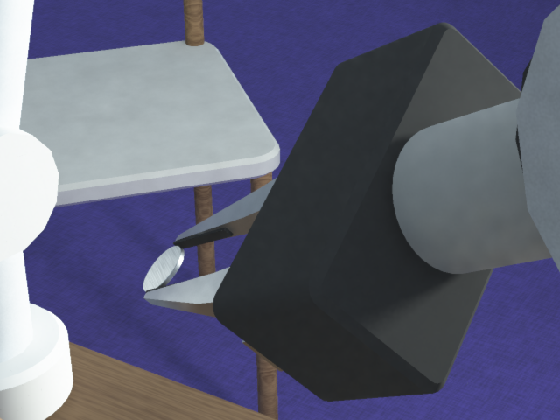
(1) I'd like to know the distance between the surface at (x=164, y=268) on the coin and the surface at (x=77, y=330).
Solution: 1676 millimetres.
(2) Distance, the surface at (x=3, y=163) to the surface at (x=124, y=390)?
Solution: 156 millimetres.
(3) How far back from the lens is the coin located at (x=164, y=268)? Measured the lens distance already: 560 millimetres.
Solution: 560 millimetres.
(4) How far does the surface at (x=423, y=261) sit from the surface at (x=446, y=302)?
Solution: 15 millimetres.
